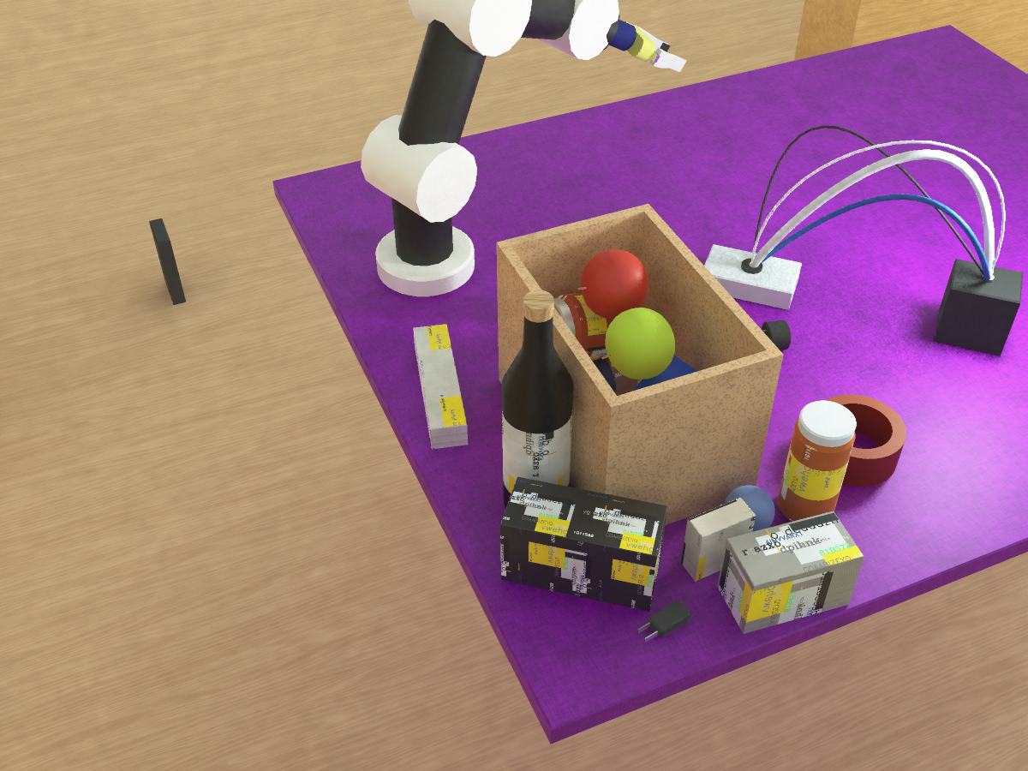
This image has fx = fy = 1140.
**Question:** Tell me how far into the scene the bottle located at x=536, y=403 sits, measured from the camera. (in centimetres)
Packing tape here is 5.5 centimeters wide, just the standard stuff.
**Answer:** About 118 centimeters

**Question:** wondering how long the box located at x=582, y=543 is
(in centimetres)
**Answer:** About 16.7 centimeters

